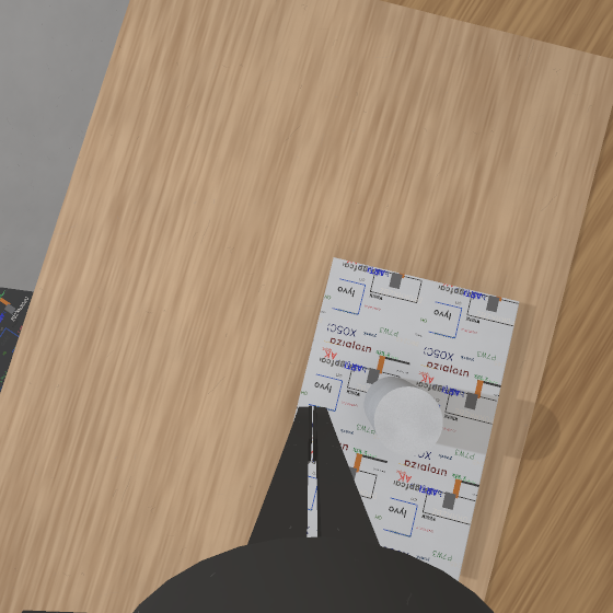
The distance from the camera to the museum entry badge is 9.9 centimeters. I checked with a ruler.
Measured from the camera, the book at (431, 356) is 31.7 centimeters away.
